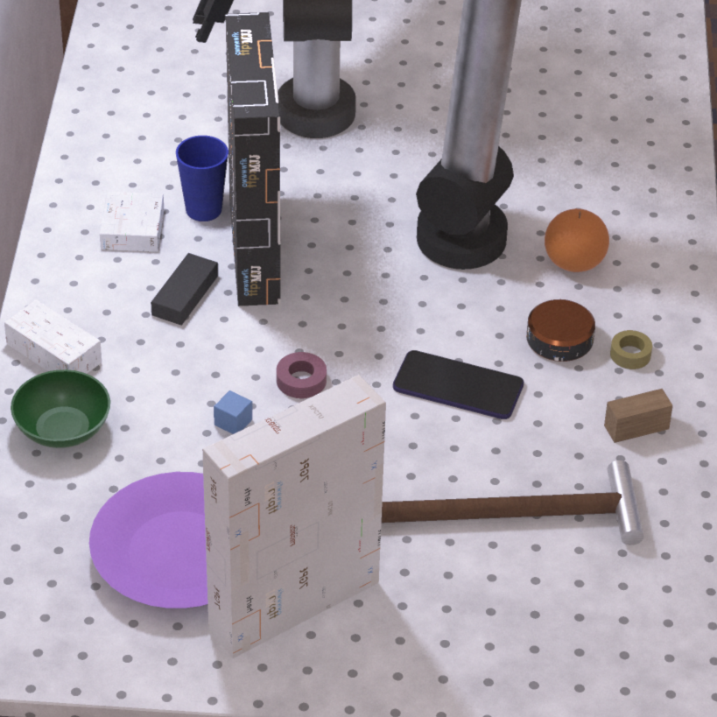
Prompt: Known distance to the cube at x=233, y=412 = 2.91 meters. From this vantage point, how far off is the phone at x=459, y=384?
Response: roughly 2.99 meters

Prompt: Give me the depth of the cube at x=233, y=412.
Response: 2.91 meters

